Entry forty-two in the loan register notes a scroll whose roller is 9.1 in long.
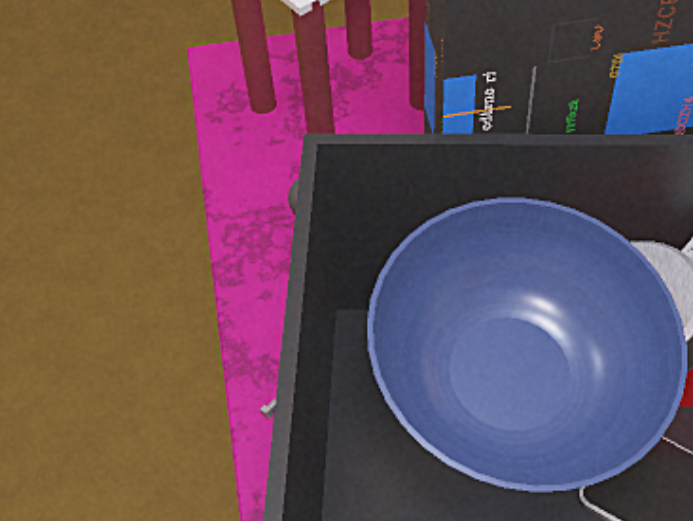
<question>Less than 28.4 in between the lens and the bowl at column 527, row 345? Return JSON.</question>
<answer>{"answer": true}</answer>
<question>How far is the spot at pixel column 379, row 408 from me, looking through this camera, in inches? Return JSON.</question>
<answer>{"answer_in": 26.7}</answer>
